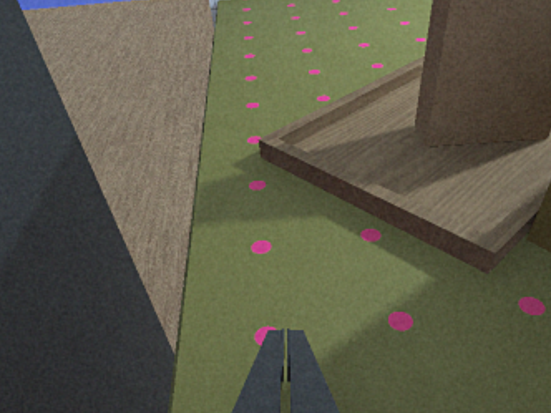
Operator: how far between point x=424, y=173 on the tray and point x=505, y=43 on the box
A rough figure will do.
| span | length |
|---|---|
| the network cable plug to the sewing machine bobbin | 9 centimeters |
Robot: 7 centimeters
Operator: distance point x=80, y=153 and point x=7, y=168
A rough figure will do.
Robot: 20 centimeters
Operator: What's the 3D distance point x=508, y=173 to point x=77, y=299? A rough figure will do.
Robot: 57 centimeters
